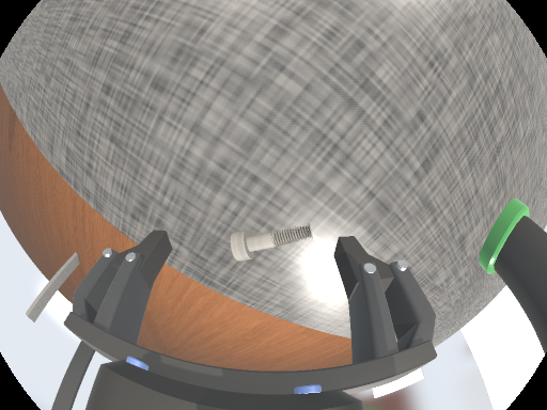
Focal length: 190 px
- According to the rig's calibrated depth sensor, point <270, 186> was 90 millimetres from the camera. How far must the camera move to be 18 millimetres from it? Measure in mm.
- 72 millimetres
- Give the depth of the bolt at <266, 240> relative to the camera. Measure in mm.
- approximately 91 millimetres
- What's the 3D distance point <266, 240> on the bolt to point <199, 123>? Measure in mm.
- approximately 63 millimetres
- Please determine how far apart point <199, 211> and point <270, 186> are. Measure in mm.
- approximately 41 millimetres
